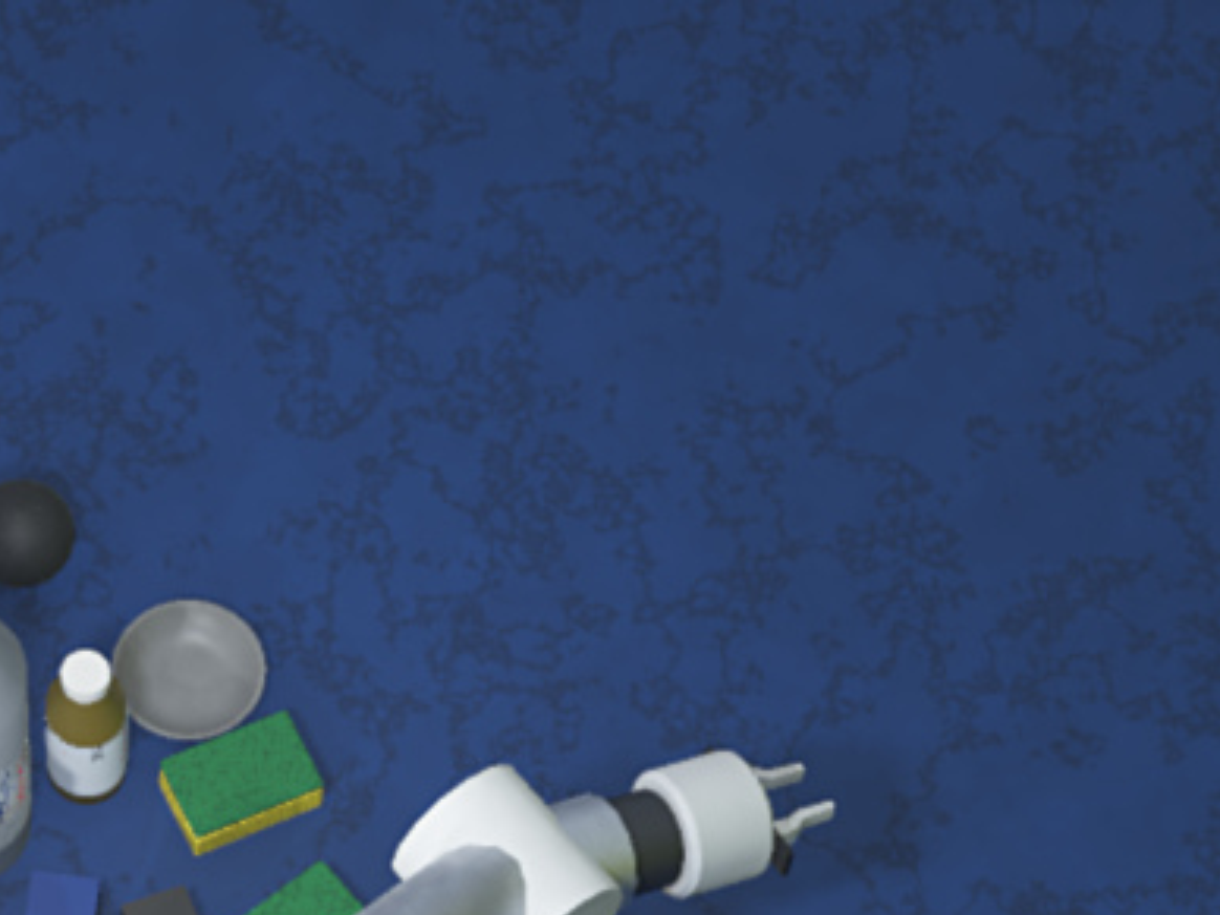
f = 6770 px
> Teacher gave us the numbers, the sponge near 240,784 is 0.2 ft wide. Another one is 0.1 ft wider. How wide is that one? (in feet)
0.3 ft.
